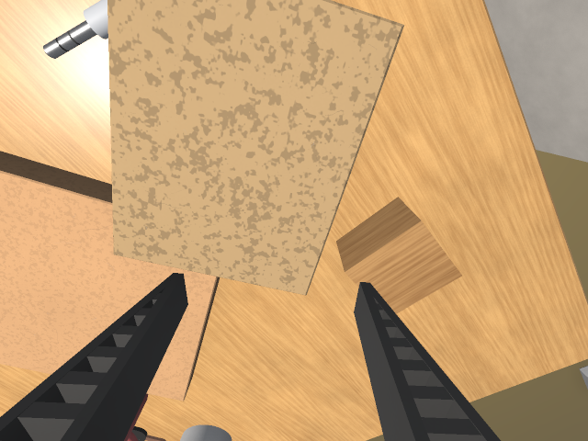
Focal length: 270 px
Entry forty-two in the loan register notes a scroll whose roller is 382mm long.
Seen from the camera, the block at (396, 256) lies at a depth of 154mm.
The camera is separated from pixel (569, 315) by 220mm.
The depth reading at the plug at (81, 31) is 131mm.
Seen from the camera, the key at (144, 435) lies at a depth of 291mm.
